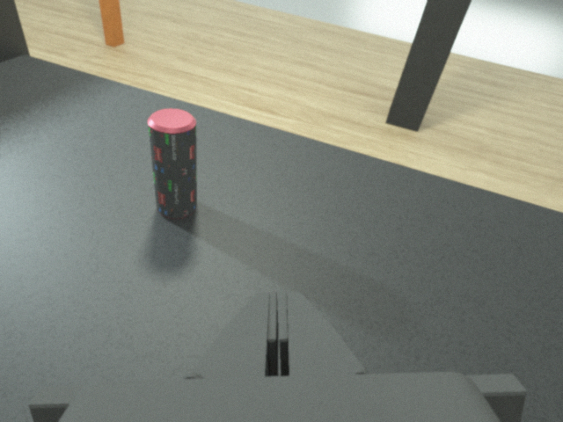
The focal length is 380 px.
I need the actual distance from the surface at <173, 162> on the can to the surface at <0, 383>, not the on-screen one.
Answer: about 25.9 centimeters
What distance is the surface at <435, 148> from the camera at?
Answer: about 237.6 centimeters
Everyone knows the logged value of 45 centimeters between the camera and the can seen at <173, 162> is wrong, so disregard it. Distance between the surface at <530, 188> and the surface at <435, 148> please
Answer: about 56.5 centimeters
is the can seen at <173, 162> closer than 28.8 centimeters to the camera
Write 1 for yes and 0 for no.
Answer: 0
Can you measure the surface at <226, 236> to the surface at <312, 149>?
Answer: about 27.3 centimeters
